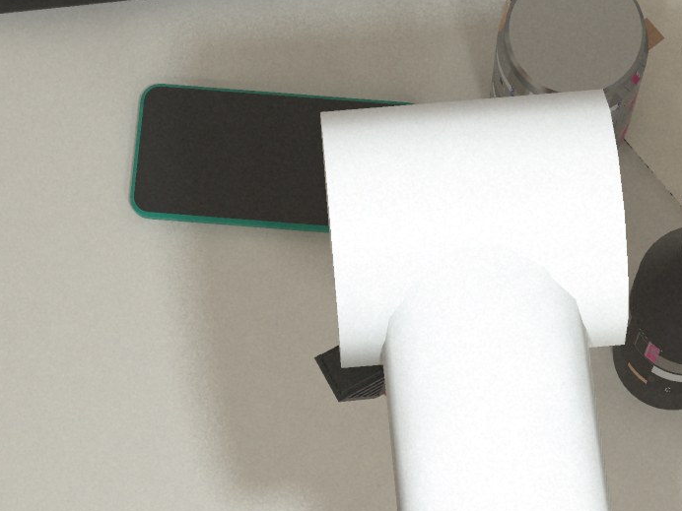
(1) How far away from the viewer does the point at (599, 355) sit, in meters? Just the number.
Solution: 1.492
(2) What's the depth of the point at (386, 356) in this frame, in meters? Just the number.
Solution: 1.057
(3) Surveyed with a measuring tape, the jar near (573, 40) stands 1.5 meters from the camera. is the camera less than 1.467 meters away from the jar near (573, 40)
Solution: no
